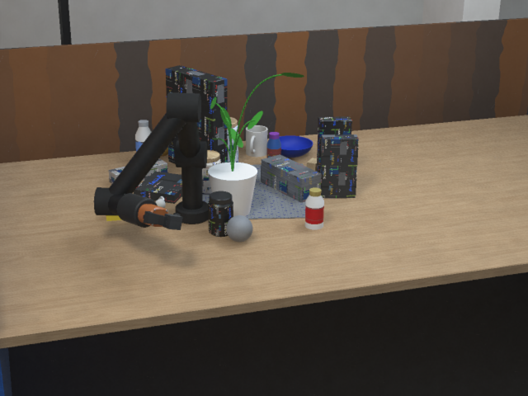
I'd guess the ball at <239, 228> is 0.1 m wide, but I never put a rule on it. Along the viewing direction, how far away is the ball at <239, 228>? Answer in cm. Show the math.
True size ≈ 6.3 cm
Opposite edges: (226, 228), (252, 228)
Size in the image = 252 - 226 = 26 px
Focal length ≈ 910 px
Distance from the camera = focal length × true size / size in the image = 910 × 6.3 / 26 = 220.5 cm
